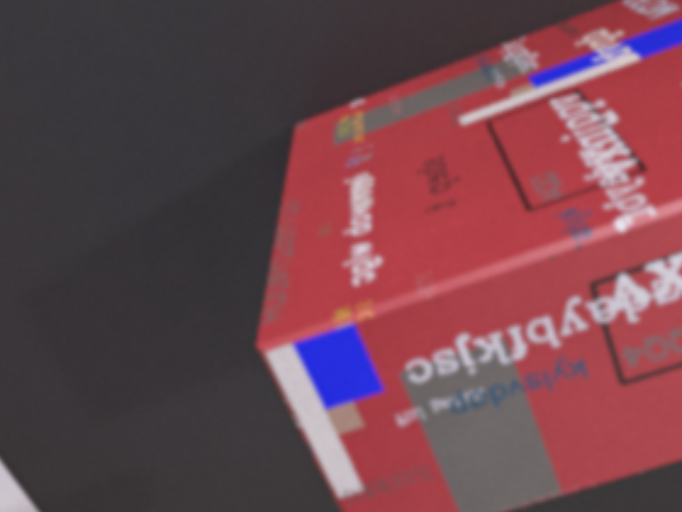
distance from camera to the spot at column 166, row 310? 192 millimetres
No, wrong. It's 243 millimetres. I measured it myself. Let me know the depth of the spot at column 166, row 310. 243 millimetres
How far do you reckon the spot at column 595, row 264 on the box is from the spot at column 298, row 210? 64 millimetres
